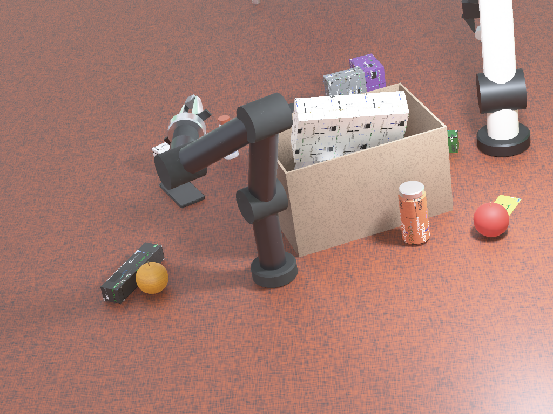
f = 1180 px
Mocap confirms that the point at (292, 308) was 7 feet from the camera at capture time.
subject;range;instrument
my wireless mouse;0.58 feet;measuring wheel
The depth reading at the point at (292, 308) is 7 feet.
